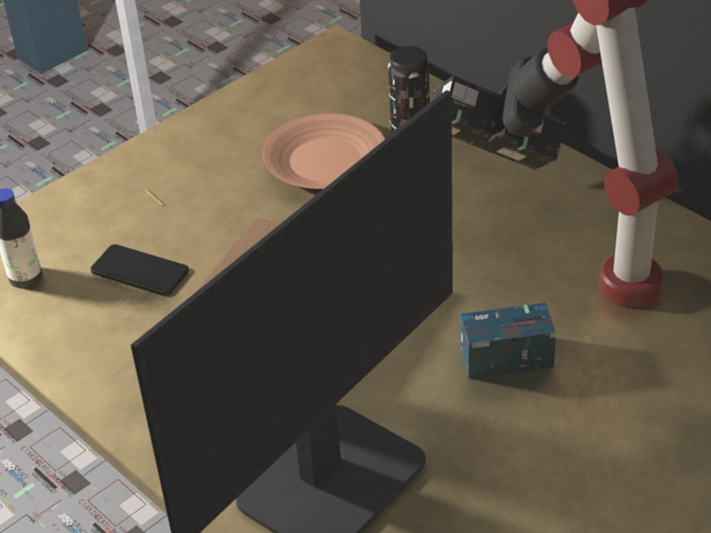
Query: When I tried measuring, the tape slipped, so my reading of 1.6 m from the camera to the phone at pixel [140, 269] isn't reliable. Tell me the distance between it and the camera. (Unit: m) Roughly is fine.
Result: 2.2 m
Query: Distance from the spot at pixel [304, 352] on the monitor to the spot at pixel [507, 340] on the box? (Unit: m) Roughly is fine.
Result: 0.4 m
